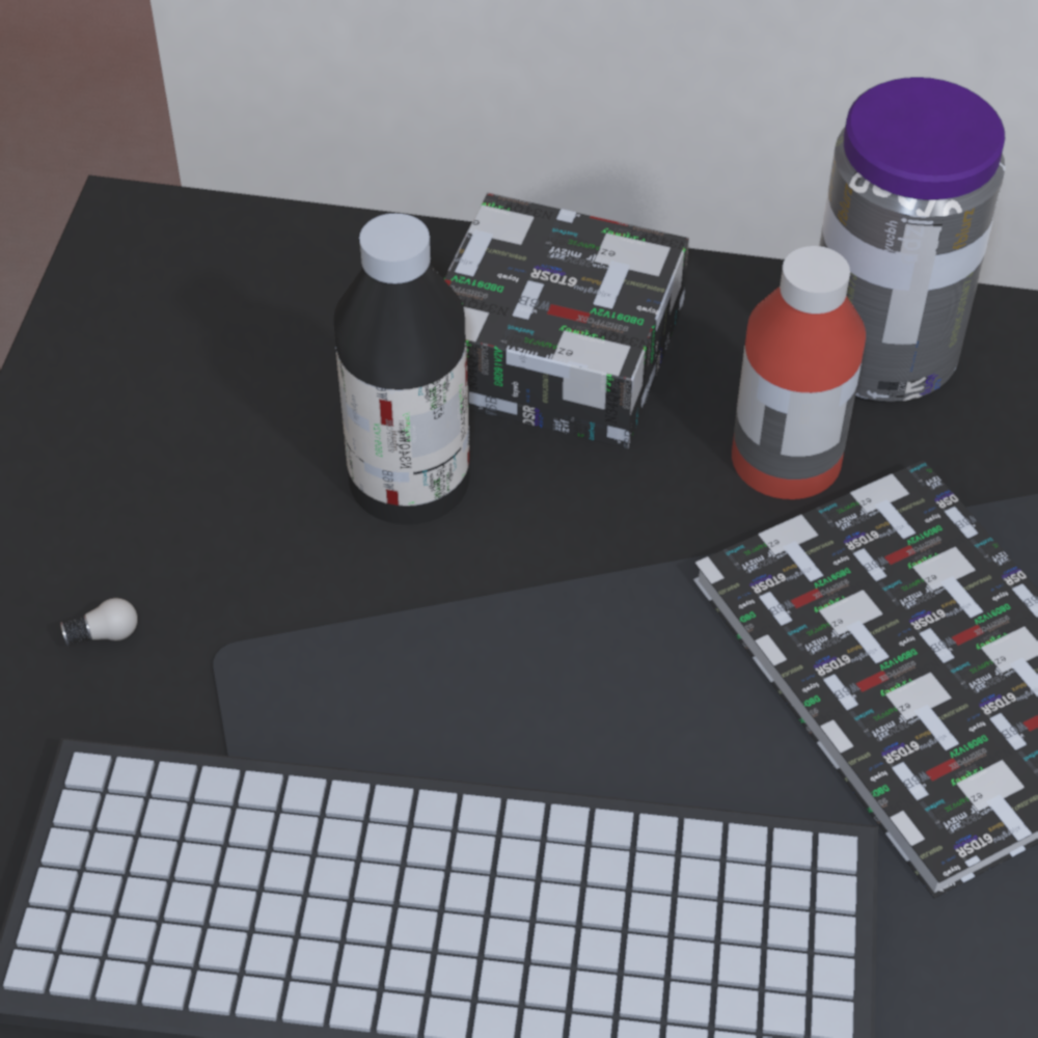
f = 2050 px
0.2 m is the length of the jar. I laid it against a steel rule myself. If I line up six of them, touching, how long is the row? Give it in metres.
1.2
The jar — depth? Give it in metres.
1.16
